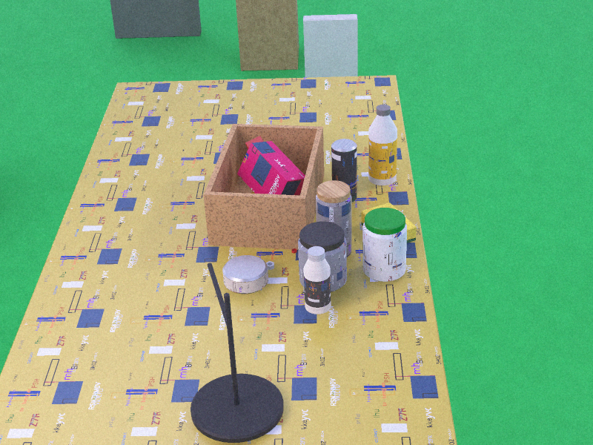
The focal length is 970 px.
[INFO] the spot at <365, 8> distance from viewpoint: 5.5m
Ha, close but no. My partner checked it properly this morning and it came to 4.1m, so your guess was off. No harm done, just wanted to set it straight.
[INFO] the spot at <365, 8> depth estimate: 4.1m
